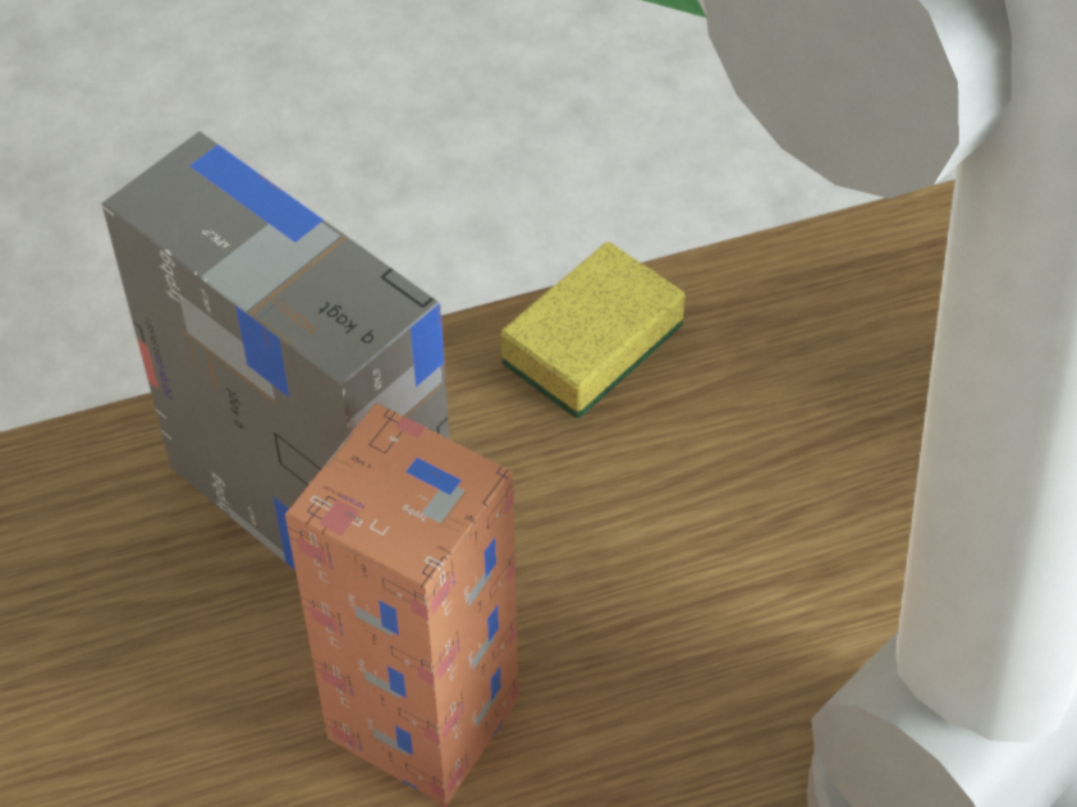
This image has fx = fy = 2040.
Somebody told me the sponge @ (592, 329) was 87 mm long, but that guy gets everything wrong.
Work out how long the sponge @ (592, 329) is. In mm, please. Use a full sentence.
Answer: The overall length of the sponge @ (592, 329) works out to 94 mm.
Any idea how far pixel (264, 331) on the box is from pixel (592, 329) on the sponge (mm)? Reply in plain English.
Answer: Straight-line distance, pixel (264, 331) on the box to pixel (592, 329) on the sponge: 270 mm.
